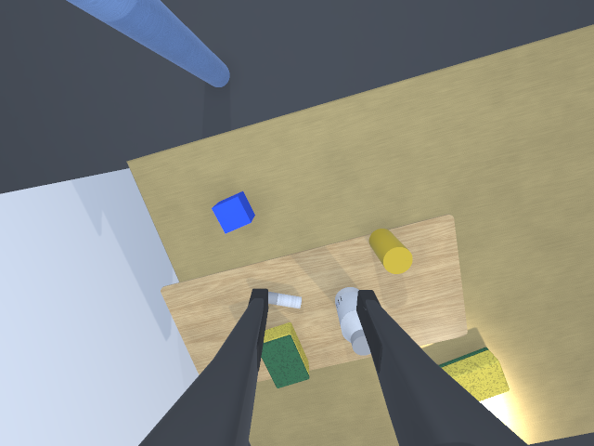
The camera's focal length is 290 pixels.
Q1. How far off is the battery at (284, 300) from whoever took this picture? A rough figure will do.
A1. Roughly 18 inches

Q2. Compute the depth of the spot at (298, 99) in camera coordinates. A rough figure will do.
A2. Roughly 44 inches

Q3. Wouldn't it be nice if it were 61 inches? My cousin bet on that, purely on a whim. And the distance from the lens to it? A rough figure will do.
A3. Roughly 44 inches

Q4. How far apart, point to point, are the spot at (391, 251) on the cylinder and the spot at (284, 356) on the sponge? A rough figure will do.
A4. Roughly 10 inches

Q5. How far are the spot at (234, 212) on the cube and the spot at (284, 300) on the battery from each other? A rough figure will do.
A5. Roughly 6 inches

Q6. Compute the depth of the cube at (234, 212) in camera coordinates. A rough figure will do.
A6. Roughly 15 inches

